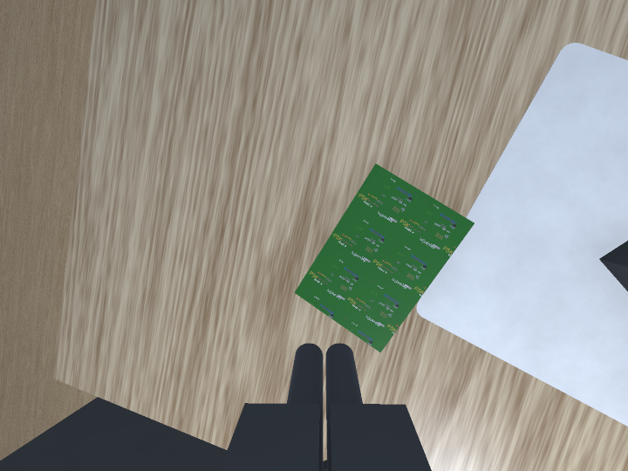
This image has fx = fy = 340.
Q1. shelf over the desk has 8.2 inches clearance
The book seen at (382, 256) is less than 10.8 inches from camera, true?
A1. no

